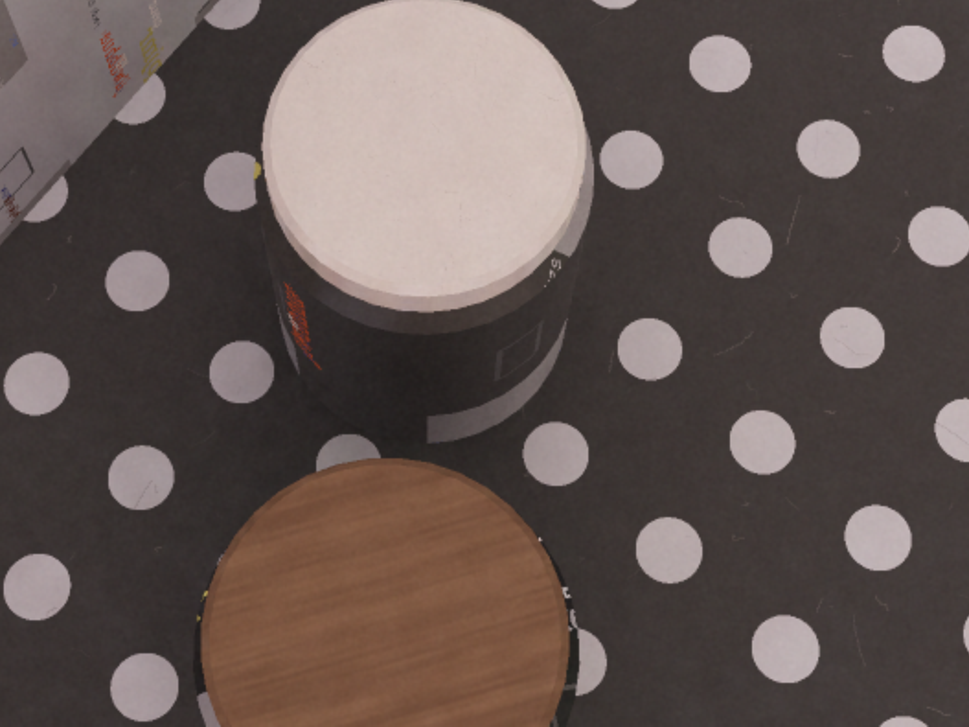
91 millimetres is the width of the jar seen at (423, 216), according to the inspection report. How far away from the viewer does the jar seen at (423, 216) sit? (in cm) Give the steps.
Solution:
Actual size = 9.1 cm (from the question)
Opposite edges: (254, 184), (580, 252)
Apparent size = sqrt((580 - 254)**2 + (252 - 184)**2) = 333 px
Focal length ~ 2170 px
Distance from the camera = focal length * actual size / apparent size = 2170 * 9.1 / 333 = 59.3 cm
